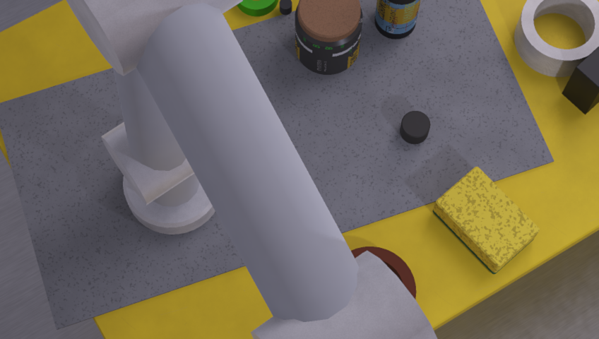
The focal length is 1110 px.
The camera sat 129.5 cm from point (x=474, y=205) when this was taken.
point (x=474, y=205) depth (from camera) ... 129.5 cm
